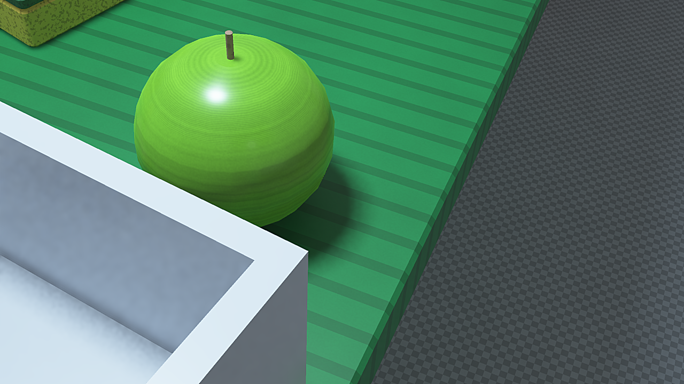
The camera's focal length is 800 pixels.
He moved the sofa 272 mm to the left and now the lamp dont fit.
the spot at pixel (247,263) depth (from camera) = 203 mm
